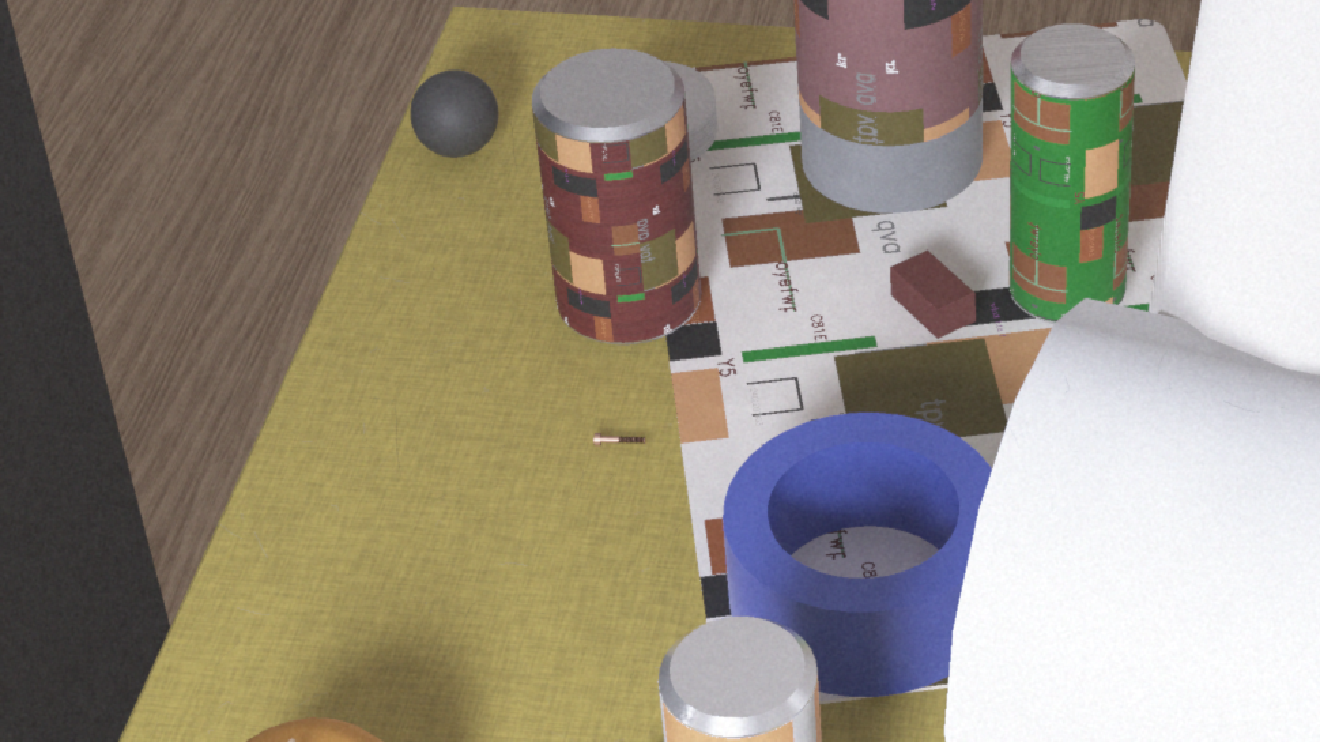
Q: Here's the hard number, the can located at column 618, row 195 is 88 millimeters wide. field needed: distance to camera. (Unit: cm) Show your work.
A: Actual size ≈ 8.8 cm (your figure)
Endpoints: (545, 202), (692, 190)
Apparent size = √((692 − 545)² + (202 − 190)²) = 147 px
Focal length ≈ 2810 px
Depth = focal length × actual size ÷ apparent size = 2810 × 8.8 ÷ 147 = 168.2 cm
